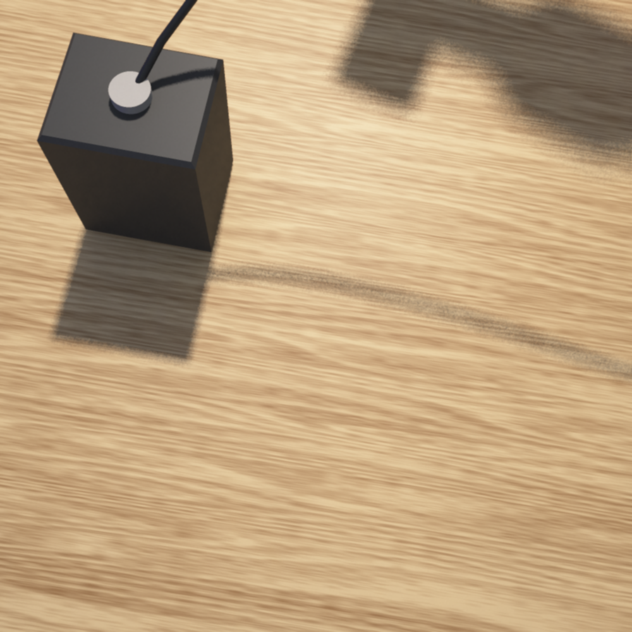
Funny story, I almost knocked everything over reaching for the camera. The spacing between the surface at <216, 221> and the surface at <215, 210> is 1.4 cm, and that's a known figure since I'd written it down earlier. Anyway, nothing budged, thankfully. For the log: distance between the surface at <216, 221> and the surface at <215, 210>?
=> 1.4 cm.
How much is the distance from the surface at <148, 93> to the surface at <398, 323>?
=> About 20.1 cm.
